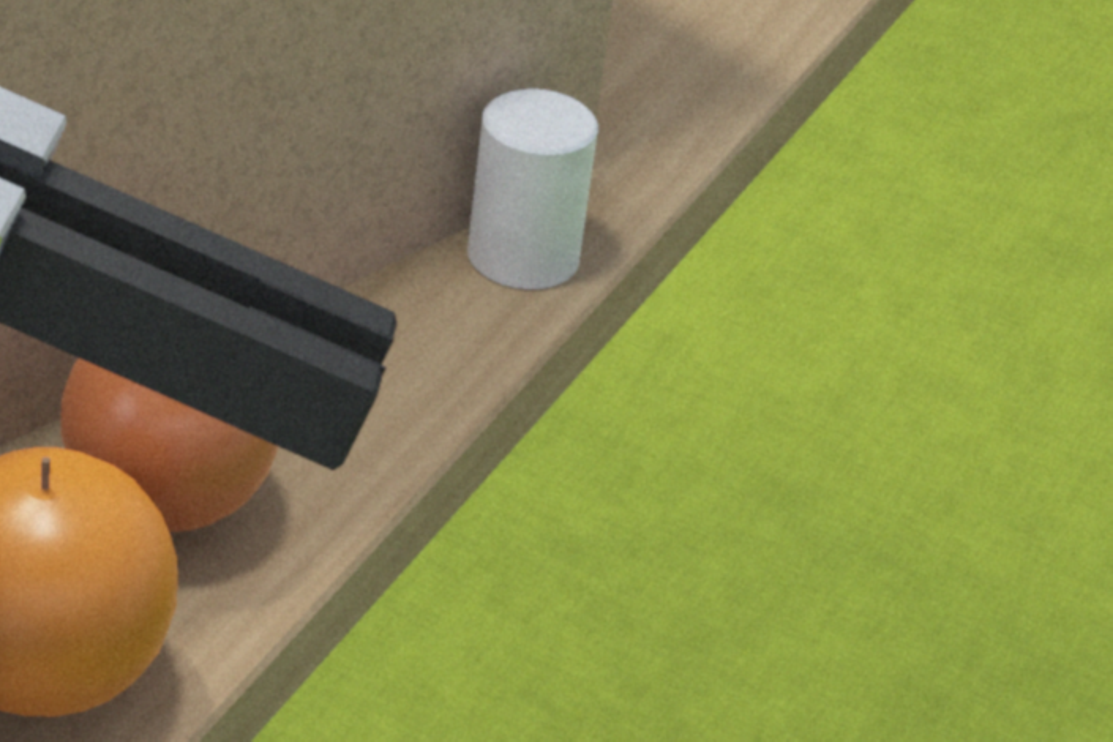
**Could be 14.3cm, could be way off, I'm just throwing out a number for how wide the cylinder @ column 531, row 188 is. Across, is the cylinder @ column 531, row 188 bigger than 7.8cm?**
No

